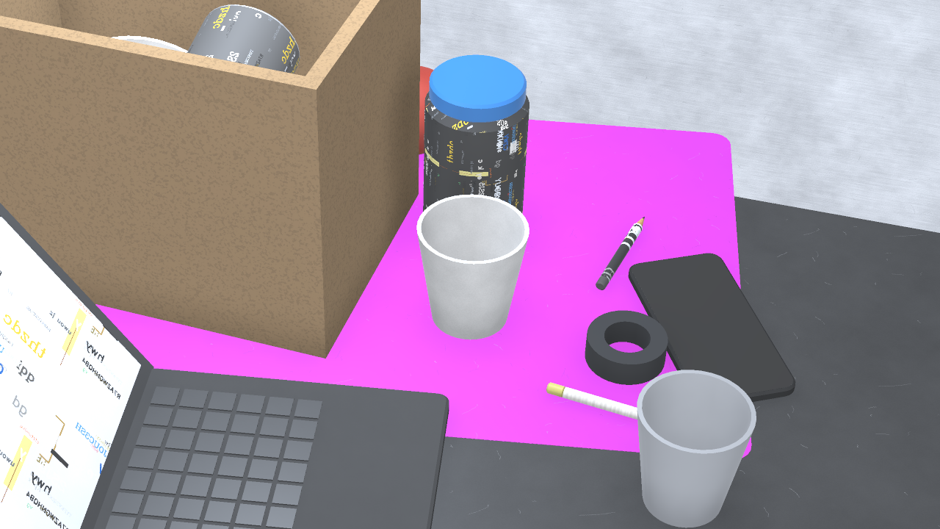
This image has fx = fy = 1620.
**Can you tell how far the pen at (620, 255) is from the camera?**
approximately 120.3 centimeters

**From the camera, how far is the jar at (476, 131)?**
approximately 113.3 centimeters

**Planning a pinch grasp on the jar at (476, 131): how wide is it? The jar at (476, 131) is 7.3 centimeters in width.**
7.3 centimeters

